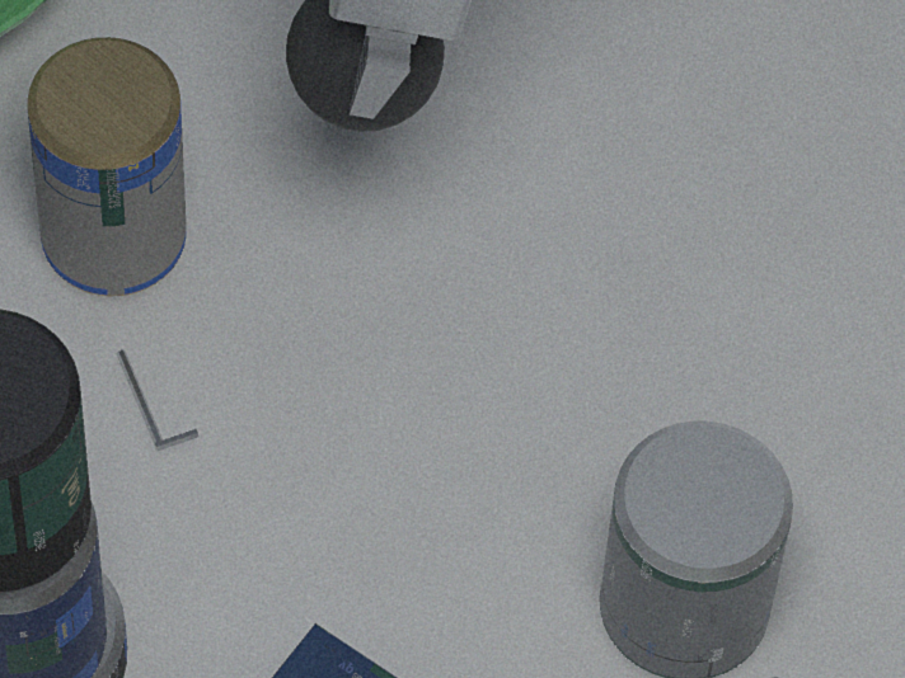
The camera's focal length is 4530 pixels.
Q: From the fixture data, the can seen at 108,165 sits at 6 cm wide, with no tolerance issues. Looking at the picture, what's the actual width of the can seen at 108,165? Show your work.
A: Real span = 6.0 cm (given)
No estimate is needed, so the answer is 6.0 cm.
